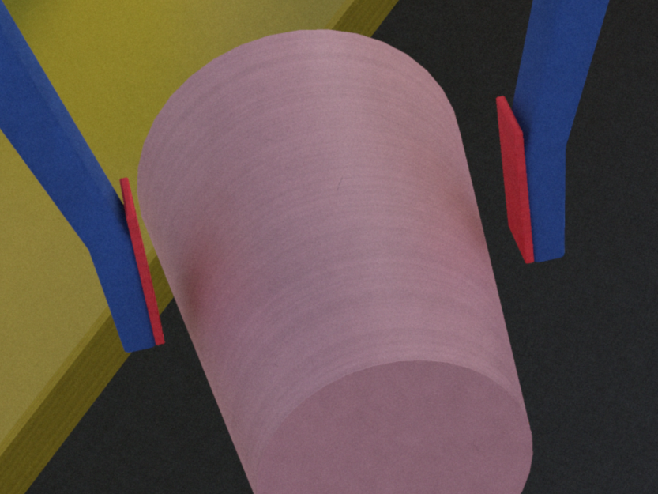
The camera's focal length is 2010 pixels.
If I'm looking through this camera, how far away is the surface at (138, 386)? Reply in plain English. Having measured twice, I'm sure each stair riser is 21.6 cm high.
Measured from the camera, the surface at (138, 386) is 154.7 cm away.
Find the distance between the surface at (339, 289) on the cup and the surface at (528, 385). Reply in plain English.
The direct distance between the surface at (339, 289) on the cup and the surface at (528, 385) works out to 114.6 cm.
